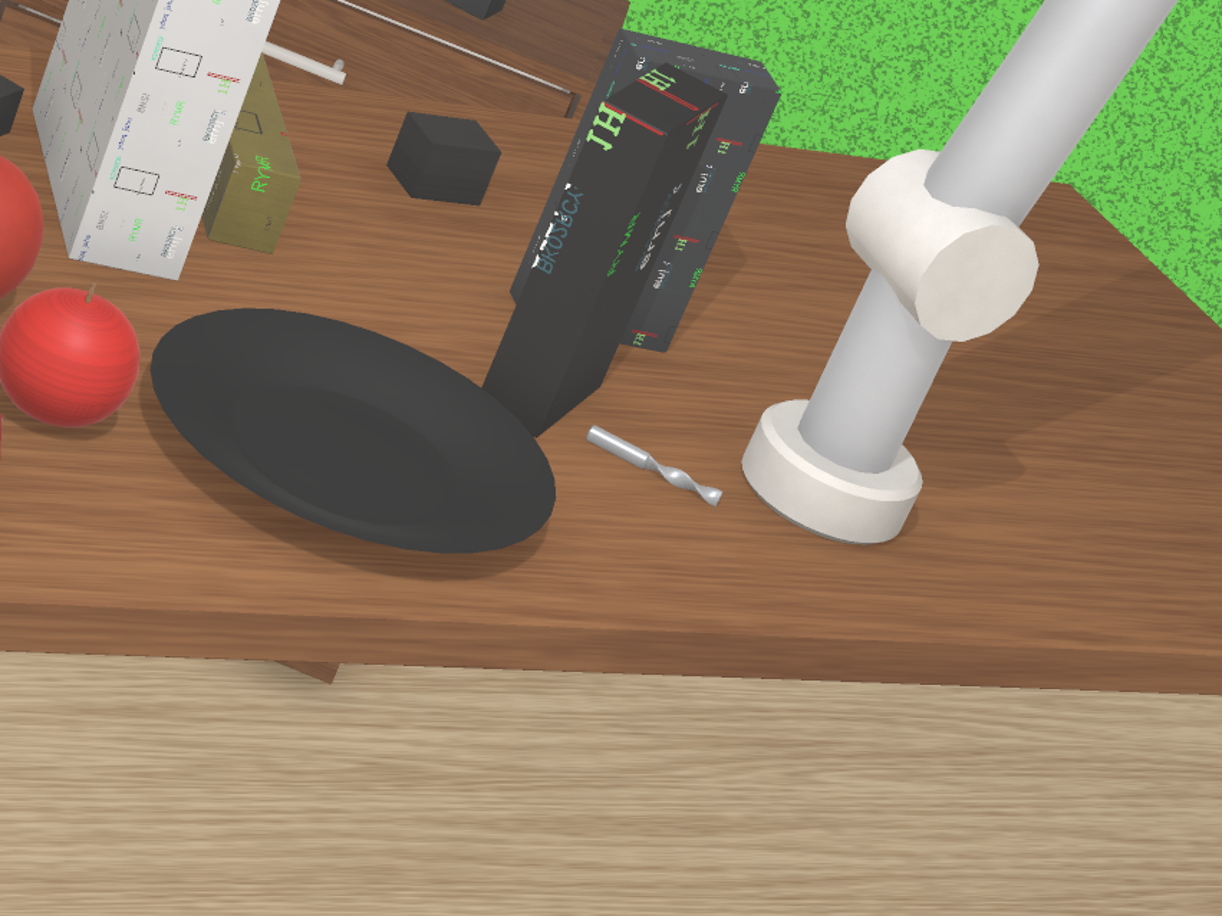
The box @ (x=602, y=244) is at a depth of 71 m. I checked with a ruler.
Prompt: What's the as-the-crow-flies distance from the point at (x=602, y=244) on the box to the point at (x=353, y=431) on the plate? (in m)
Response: Approx. 0.16 m.

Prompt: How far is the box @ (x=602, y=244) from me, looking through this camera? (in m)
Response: Roughly 1.72 m. The 71 m figure must have the wrong number or unit.

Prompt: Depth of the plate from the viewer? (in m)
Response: Approx. 1.7 m.

